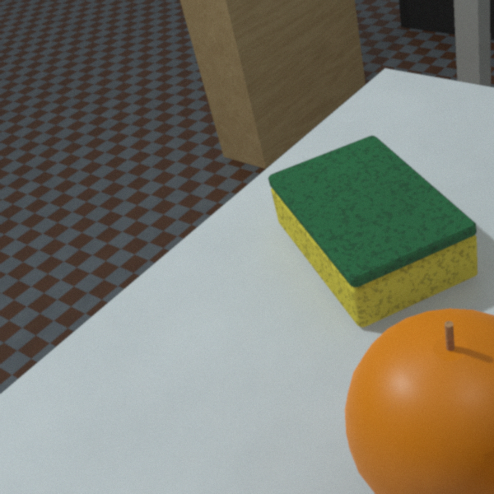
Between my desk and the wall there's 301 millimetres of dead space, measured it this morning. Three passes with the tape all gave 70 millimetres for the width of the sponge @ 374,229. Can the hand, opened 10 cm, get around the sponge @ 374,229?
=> yes
